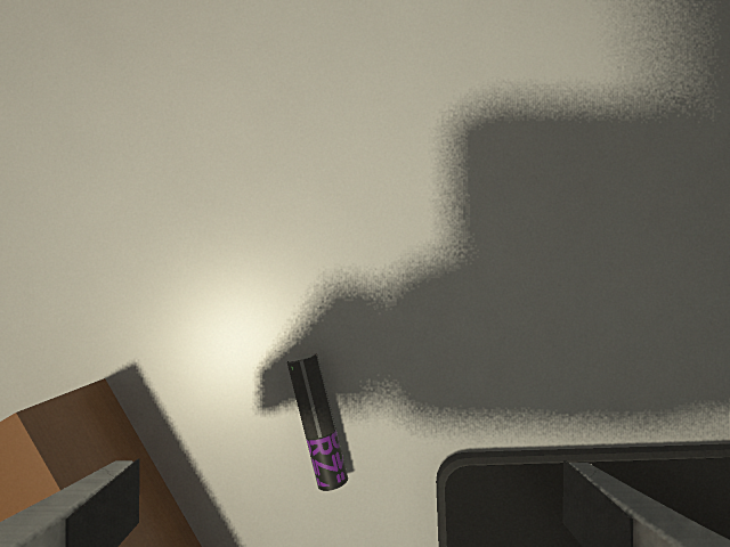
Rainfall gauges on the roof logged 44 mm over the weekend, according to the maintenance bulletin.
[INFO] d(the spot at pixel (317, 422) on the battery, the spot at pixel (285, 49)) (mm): 128
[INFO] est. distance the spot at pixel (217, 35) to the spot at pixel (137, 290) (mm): 94
